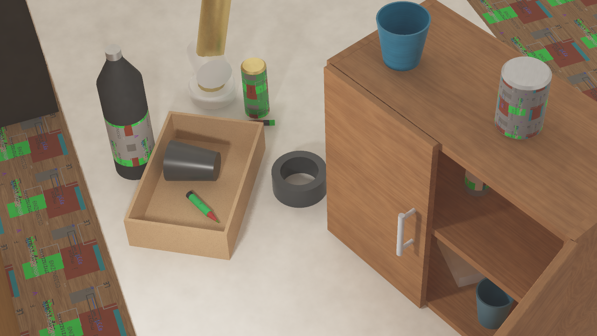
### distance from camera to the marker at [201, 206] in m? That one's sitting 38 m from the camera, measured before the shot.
About 2.11 m, going by the photo. Is 38 m a typo?

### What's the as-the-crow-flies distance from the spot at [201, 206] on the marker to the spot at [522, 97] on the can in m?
0.77 m

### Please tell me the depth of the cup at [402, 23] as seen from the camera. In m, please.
1.77 m

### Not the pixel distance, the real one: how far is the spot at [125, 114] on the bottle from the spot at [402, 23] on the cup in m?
0.59 m

